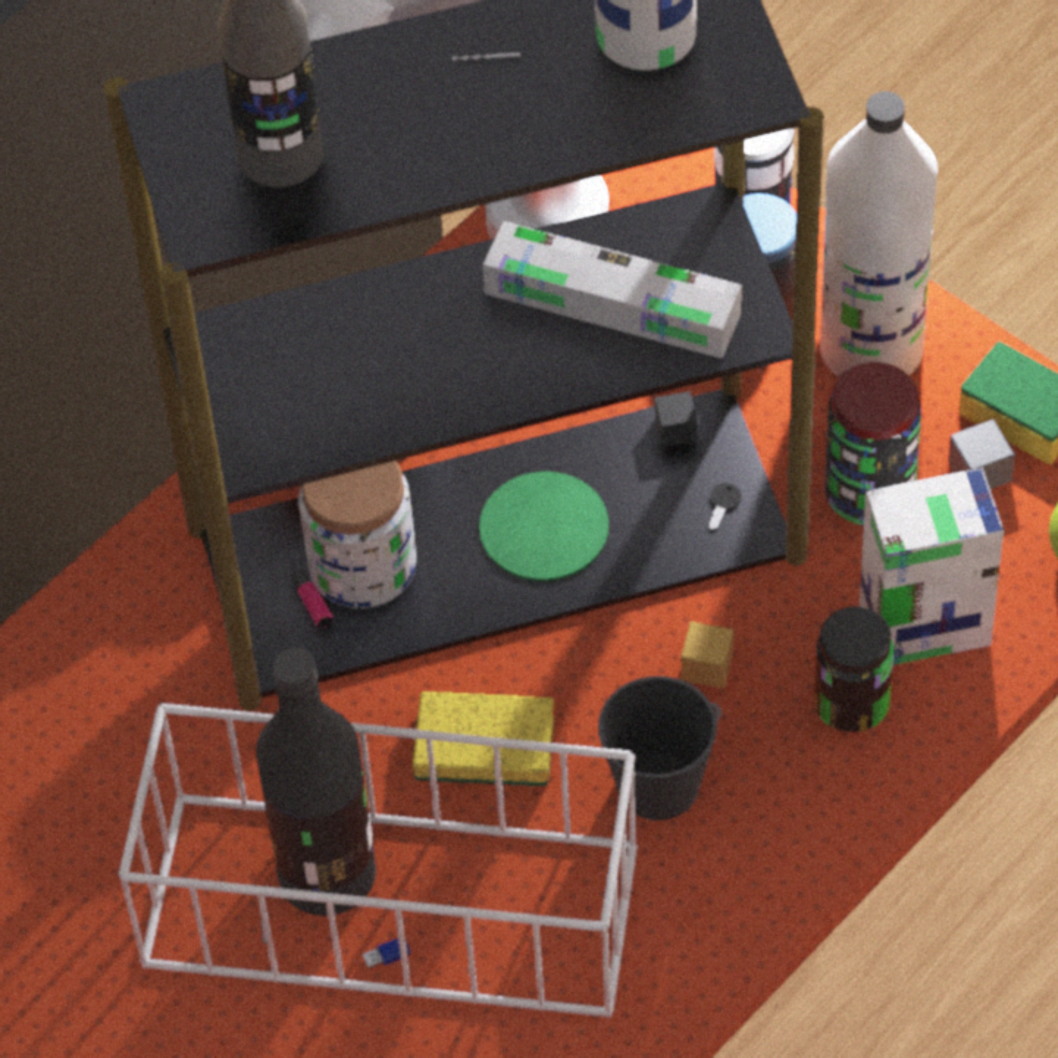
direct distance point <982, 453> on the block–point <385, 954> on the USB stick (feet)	2.1
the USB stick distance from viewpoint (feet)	10
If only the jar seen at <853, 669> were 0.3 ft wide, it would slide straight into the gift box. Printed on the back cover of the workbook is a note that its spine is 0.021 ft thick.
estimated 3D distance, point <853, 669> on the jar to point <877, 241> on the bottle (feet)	1.2
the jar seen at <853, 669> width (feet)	0.2
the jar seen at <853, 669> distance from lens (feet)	10.2
